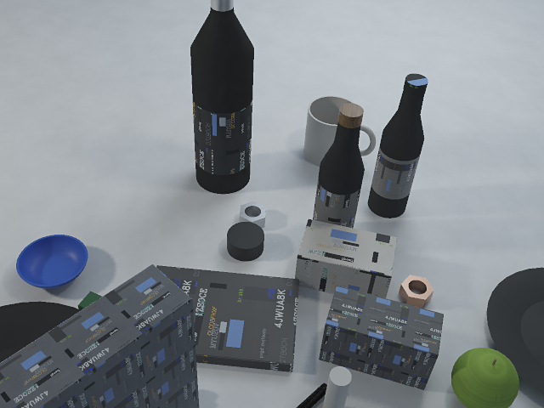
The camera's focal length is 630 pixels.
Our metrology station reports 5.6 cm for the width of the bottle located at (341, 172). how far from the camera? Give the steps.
Physical size: about 5.6 cm, as given
Edge pixels: (322, 159), (364, 167)
Size in pixels = sqrt((364 - 322)^2 + (167 - 159)^2) = 43 px
Depth = focal length * physical size / size in pixels = 630 * 5.6 / 43 = 82.0 cm
